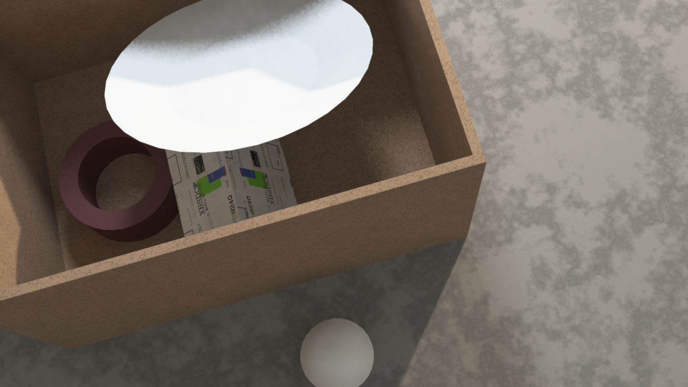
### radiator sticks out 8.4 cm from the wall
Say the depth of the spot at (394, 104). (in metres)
0.854 m

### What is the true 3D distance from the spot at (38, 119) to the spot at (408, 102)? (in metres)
0.389 m

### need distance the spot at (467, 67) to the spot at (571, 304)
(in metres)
0.264 m

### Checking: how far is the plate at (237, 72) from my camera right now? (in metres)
0.726 m

